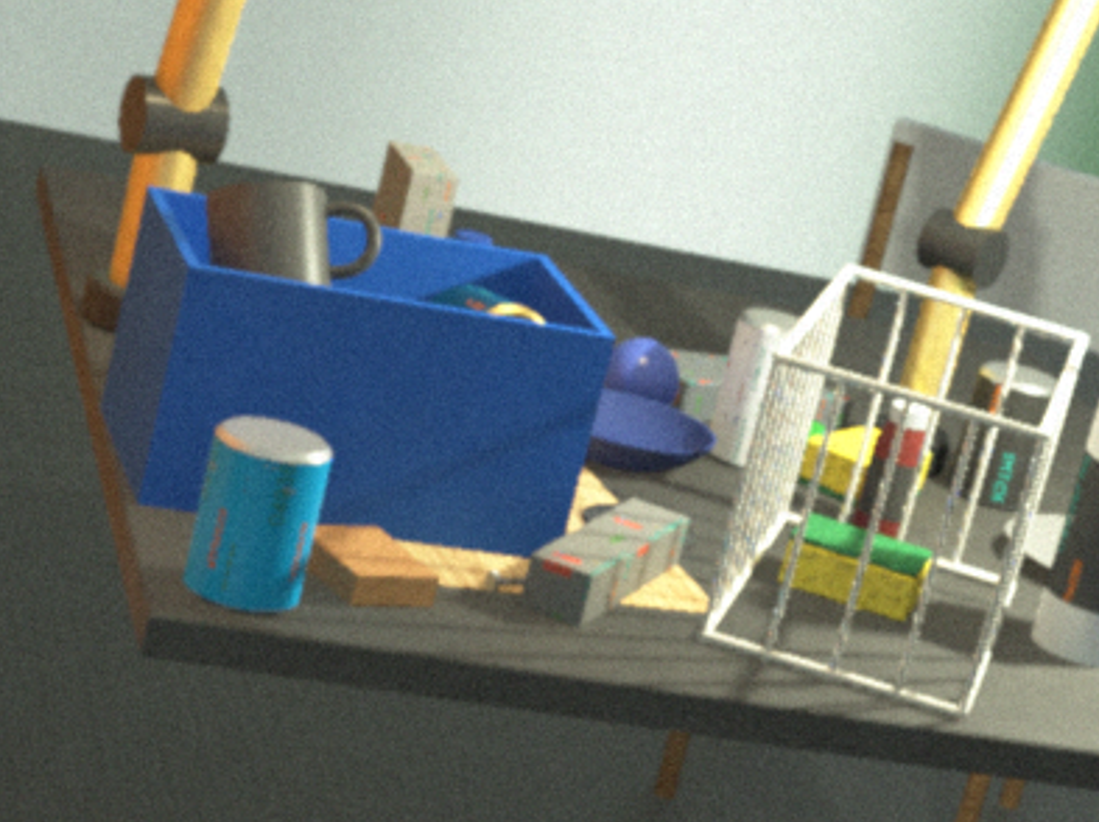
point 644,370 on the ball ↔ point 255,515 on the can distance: 0.69m.
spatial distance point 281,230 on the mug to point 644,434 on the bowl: 0.5m.
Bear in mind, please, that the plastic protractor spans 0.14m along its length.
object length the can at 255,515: 0.12m.
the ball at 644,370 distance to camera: 2.77m.
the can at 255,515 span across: 0.07m.
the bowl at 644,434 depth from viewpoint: 2.73m.
